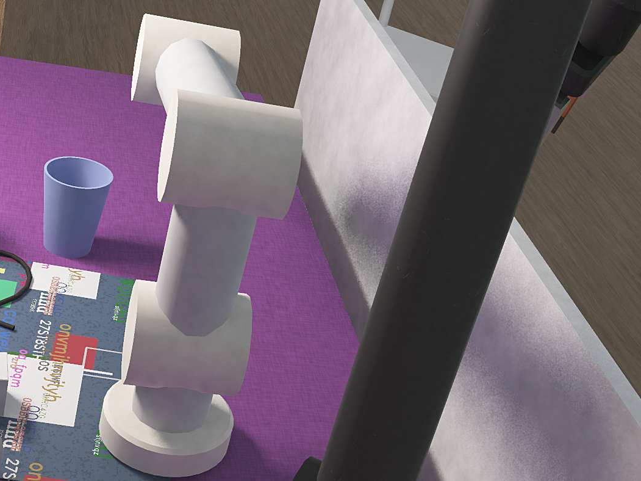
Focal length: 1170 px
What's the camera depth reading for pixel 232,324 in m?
around 1.092 m

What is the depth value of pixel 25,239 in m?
around 1.449 m

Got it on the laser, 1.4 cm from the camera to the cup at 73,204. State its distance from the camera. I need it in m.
Roughly 1.389 m. The 1.4 cm figure must have the wrong number or unit.

